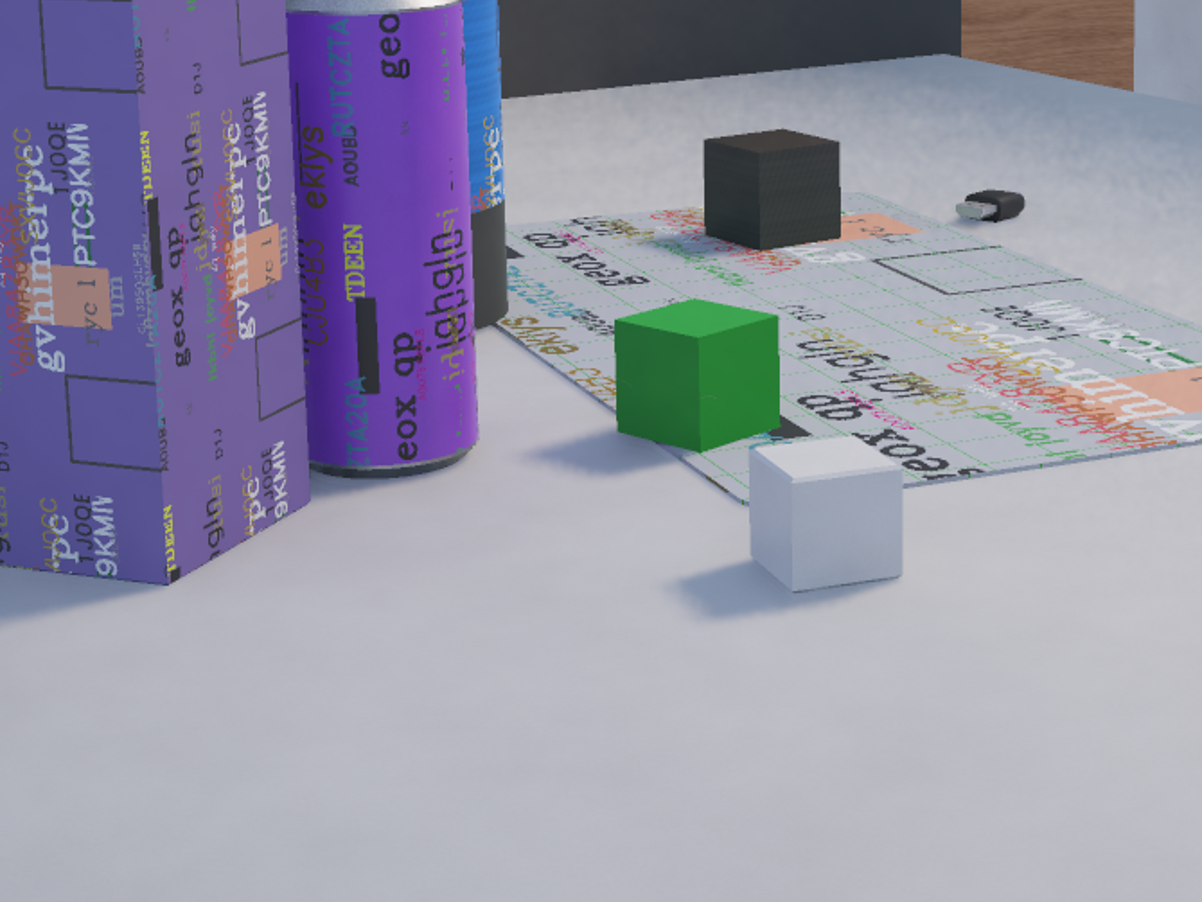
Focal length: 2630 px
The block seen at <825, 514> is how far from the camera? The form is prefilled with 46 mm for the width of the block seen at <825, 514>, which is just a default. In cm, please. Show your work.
Physical span ~ 3.8 cm
Edges: (750, 516), (901, 512)
Span in the image = sqrt((901 - 750)**2 + (516 - 512)**2) = 151 px
Distance = focal length * physical span / span in the image = 2630 * 3.8 / 151 = 66.2 cm
